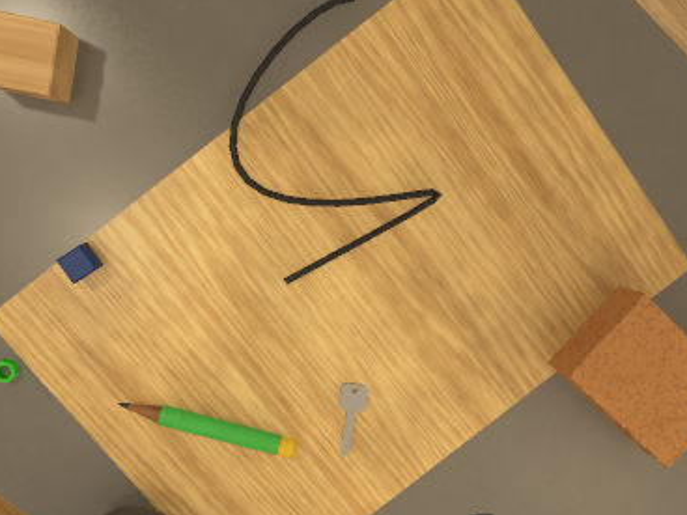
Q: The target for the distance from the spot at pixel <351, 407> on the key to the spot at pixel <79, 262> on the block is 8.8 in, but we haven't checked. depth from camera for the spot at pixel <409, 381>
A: 17.1 in
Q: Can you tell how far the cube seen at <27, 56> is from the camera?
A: 13.5 in
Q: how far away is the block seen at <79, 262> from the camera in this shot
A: 15 in
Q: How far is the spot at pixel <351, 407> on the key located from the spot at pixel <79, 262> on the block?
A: 7.7 in
